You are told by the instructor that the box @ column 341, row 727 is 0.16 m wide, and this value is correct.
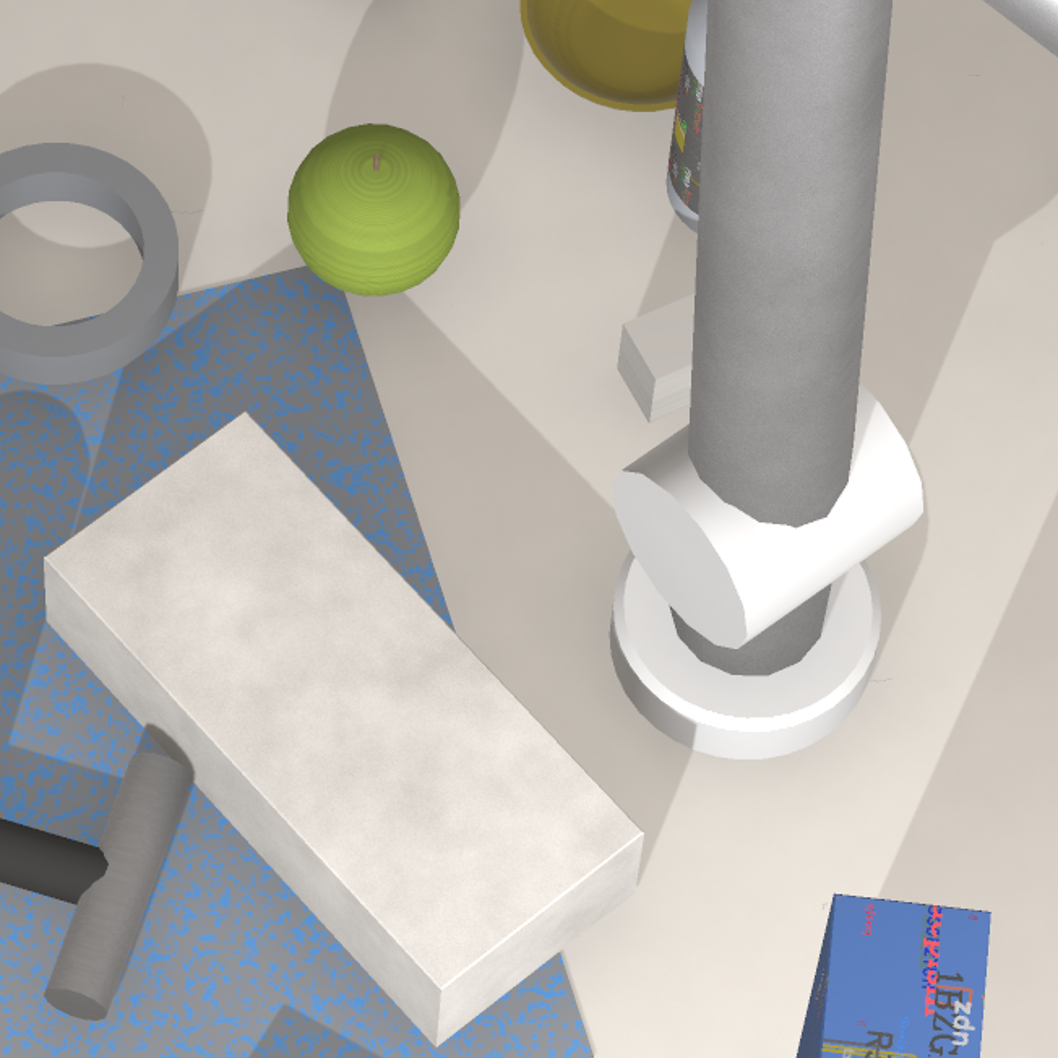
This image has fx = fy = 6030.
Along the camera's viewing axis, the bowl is 3.56 m out.
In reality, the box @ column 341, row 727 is 0.16 m wide.
